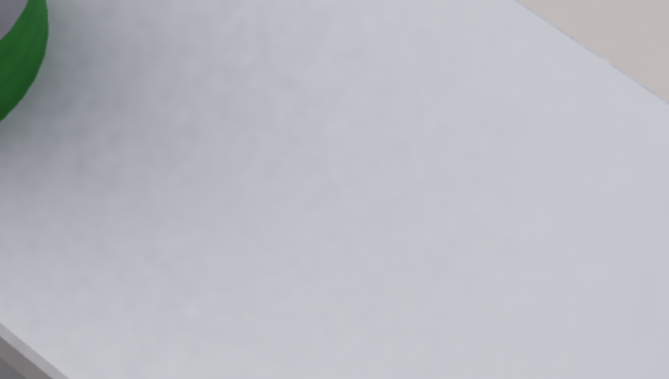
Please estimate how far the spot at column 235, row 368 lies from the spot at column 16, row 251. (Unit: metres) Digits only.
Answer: 0.033
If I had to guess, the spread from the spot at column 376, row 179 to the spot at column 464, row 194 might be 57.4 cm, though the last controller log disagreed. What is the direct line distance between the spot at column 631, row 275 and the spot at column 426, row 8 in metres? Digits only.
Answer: 0.049
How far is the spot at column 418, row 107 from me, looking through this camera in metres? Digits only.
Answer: 0.366
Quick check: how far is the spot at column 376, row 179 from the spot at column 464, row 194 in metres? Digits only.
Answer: 0.011
